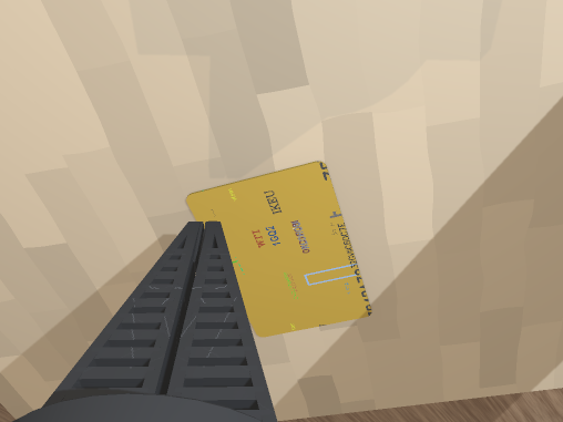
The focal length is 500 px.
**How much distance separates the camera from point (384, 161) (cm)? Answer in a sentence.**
The depth of point (384, 161) is 17.5 cm.

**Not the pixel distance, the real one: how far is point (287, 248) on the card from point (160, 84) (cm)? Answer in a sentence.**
Measured in 3D, the distance from point (287, 248) on the card to point (160, 84) is 8.1 cm.

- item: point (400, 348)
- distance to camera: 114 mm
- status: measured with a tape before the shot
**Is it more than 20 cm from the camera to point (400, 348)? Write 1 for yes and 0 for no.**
0

